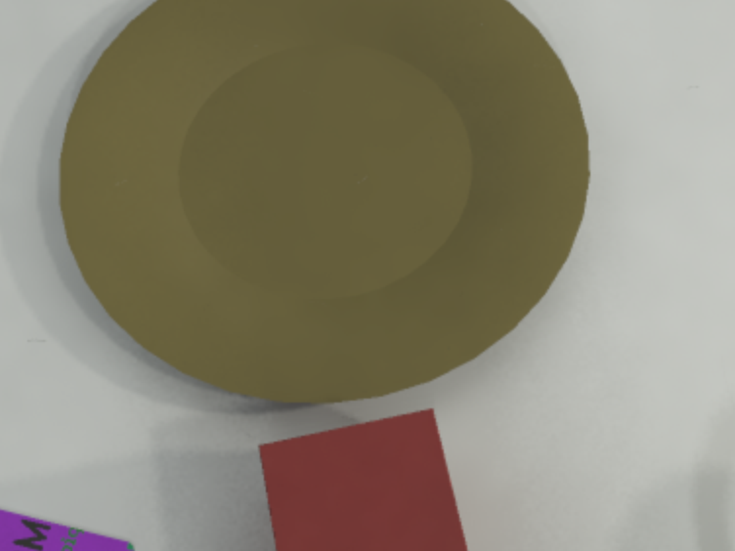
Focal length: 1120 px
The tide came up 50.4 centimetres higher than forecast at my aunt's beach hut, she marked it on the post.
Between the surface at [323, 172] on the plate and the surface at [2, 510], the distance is 16.1 centimetres.
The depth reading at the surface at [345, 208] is 40.7 centimetres.
